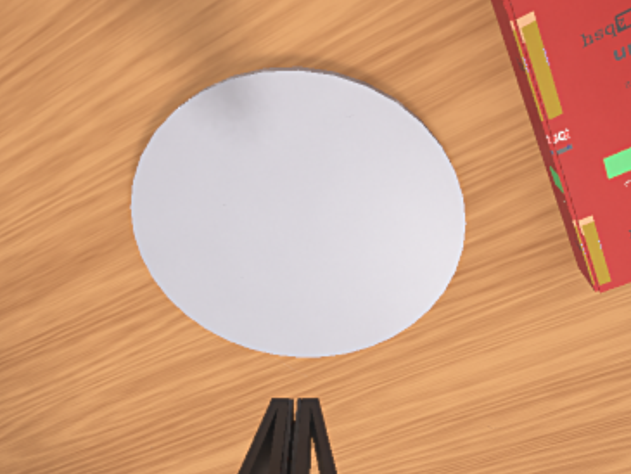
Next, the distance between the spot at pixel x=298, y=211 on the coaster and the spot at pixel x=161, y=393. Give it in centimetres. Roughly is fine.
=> 10
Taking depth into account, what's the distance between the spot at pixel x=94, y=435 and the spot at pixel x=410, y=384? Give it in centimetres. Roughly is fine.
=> 13
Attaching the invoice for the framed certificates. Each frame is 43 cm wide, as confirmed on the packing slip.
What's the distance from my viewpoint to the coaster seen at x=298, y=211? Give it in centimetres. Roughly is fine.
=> 13
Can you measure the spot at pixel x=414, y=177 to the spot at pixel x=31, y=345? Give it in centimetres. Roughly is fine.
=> 15
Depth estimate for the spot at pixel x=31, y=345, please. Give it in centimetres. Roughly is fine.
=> 17
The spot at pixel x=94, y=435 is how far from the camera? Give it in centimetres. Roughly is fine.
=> 20
